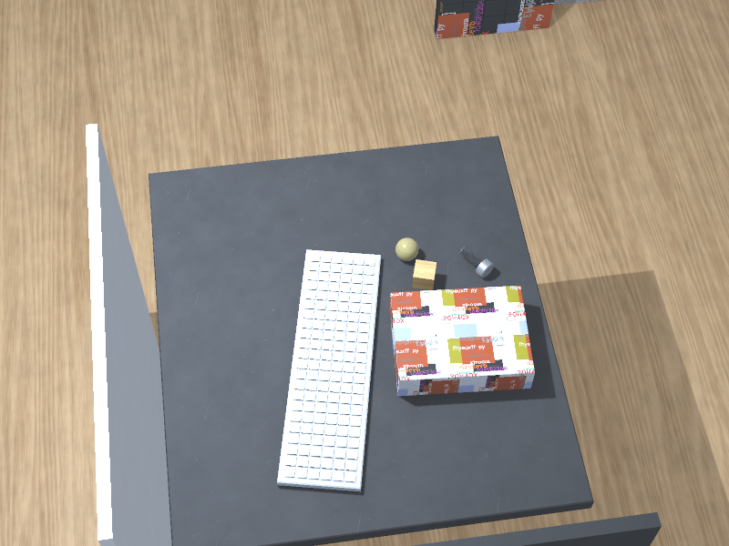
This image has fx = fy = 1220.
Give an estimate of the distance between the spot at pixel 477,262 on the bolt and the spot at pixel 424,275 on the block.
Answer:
0.3ft.
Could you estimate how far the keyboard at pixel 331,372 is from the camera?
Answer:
6.5ft.
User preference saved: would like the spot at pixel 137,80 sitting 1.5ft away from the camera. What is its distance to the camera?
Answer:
10.6ft.
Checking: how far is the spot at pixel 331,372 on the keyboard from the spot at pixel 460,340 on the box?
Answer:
0.7ft.
